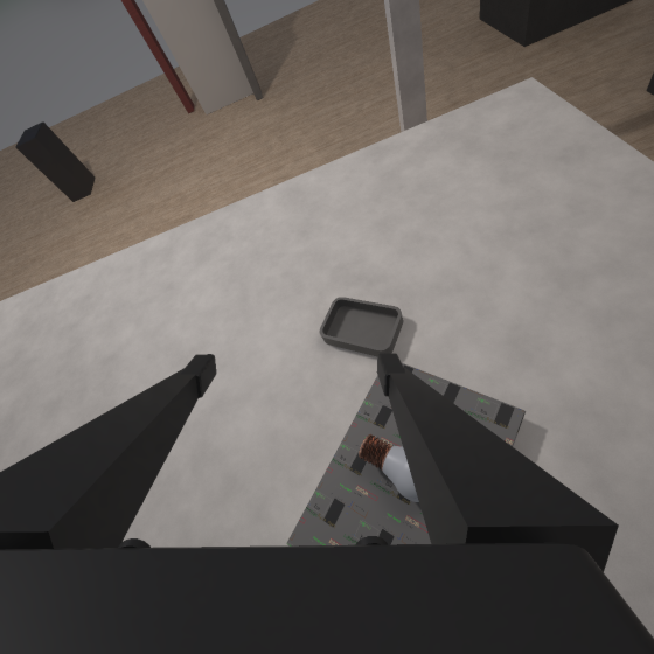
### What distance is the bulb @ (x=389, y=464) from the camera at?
32.9 centimeters.

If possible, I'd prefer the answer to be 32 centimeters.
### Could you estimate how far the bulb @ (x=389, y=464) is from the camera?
32.9 centimeters.

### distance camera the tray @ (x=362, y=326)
48.1 centimeters.

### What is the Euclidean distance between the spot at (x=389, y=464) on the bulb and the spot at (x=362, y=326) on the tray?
19.6 centimeters.

